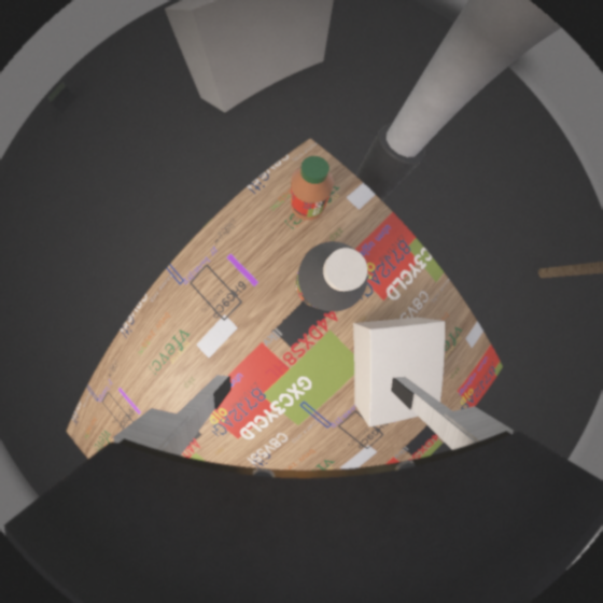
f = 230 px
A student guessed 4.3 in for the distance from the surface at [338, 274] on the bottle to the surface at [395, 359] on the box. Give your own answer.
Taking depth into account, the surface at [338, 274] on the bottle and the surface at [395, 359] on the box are 6.1 in apart.
